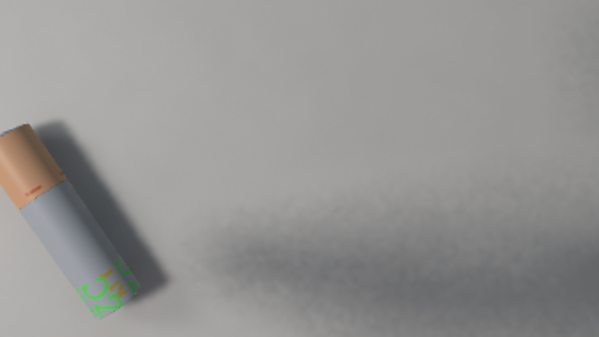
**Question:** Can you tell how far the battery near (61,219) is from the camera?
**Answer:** 16.1 cm.

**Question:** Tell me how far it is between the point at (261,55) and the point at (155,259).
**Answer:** 8 cm.

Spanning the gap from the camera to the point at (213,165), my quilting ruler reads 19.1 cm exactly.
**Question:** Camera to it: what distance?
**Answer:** 19.1 cm.

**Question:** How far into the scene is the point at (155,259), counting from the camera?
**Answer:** 18.7 cm.

